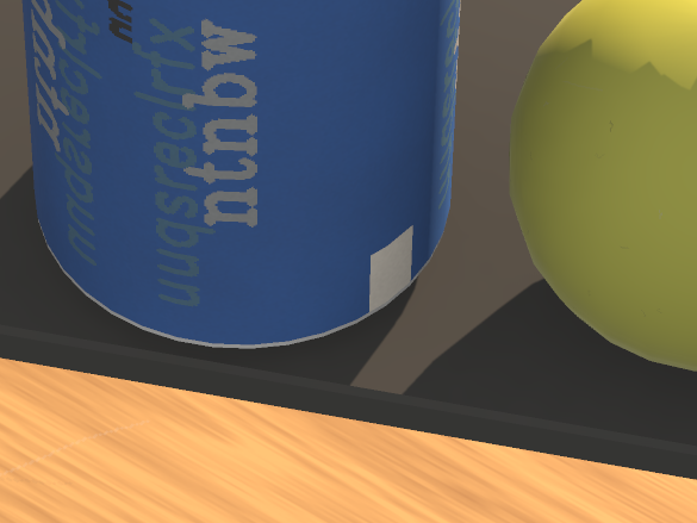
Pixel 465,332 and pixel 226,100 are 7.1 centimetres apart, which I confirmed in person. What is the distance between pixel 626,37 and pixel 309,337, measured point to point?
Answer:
Roughly 7.1 centimetres
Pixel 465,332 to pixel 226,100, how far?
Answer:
7.1 centimetres
